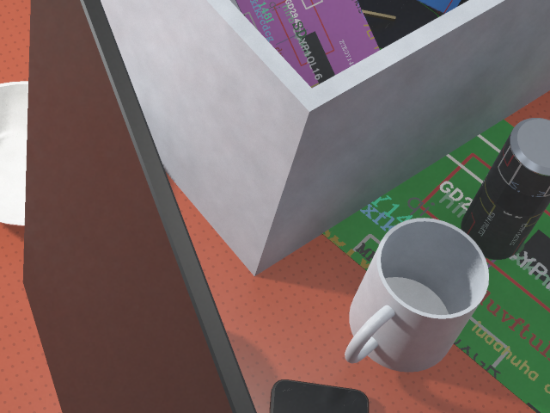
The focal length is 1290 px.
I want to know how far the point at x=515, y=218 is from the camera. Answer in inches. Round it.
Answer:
I'd say 40 inches.
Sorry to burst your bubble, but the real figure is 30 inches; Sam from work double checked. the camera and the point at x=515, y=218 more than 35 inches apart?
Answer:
no
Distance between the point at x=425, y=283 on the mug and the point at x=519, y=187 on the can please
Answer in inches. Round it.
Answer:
I get 3 inches.
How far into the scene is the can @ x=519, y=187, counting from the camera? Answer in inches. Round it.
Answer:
The camera is 29 inches from the can @ x=519, y=187.
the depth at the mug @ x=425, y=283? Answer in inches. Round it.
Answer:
It's 31 inches away.
